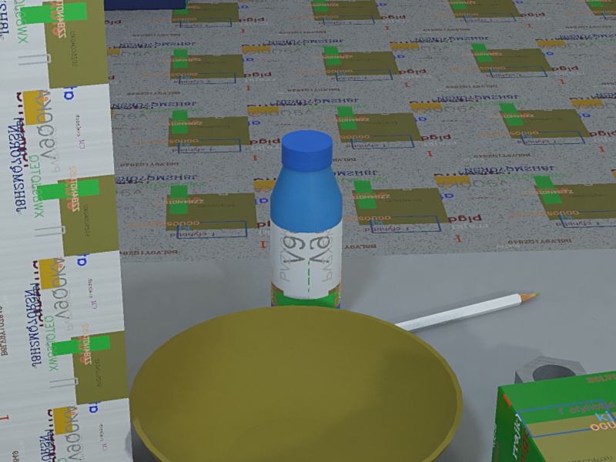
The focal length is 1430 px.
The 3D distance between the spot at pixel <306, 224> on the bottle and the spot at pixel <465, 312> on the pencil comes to 4.9 inches.
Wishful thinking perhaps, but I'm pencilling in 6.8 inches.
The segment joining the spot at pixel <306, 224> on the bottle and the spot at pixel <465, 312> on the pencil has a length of 4.9 inches.
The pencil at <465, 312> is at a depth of 34.9 inches.
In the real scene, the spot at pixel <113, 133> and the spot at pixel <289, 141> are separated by 84.1 inches, point to point.
